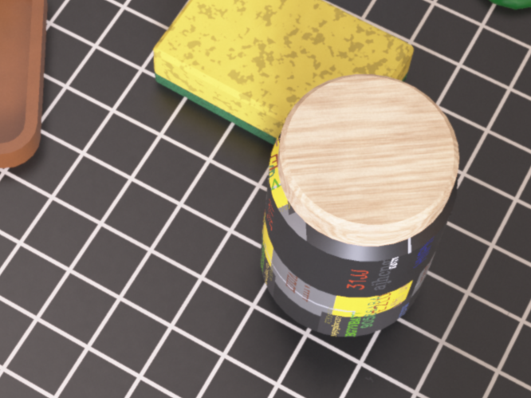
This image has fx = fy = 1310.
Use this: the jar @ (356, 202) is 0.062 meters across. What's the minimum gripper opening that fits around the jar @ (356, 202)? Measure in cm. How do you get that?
True span ≈ 6.2 cm (your figure)
There's nothing to calculate: the width is 6.2 cm.
